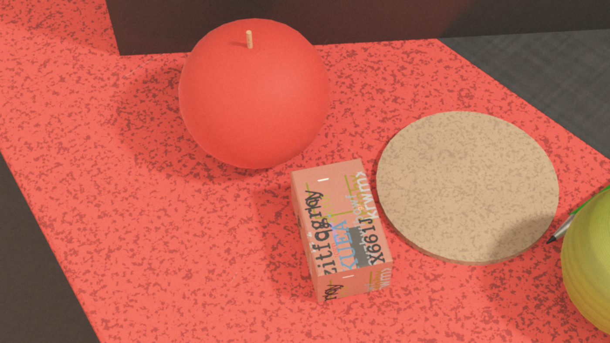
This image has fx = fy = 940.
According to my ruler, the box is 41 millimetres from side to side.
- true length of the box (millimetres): 69
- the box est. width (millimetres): 41
